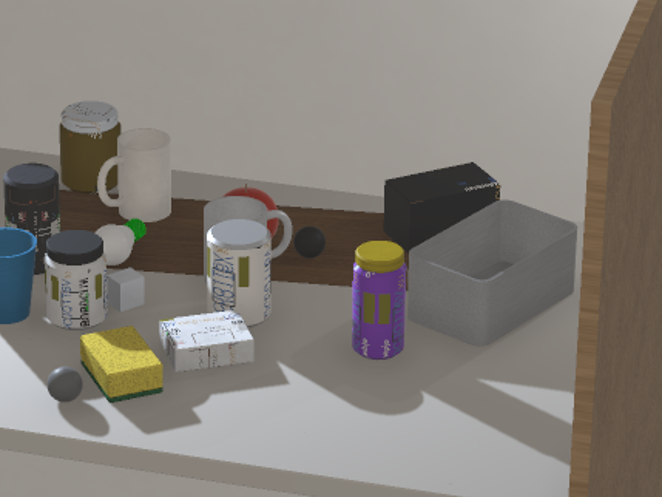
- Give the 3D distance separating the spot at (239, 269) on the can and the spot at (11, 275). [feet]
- About 0.9 ft.
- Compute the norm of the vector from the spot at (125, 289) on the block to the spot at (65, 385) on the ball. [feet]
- I get 0.8 ft.
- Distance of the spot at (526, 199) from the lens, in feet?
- That's 12.9 ft.
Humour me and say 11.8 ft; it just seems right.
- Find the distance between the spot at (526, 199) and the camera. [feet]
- It's about 12.9 ft away.
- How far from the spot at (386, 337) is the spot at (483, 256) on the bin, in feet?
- Estimated: 0.8 ft.
